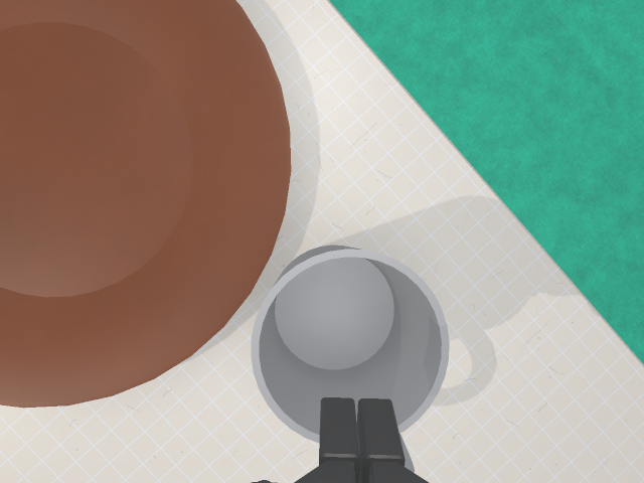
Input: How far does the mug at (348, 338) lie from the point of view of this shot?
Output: Roughly 22.9 cm
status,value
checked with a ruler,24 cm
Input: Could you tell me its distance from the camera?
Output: 24 cm
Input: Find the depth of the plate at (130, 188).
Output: Roughly 23.3 cm
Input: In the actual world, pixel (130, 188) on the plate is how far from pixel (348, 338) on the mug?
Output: Roughly 15.8 cm
